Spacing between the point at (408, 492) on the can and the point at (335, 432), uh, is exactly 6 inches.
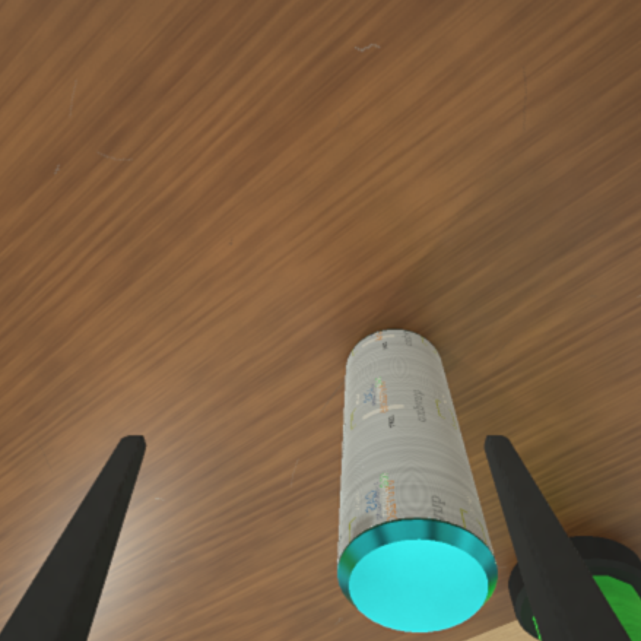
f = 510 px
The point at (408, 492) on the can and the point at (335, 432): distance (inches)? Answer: I get 6 inches.
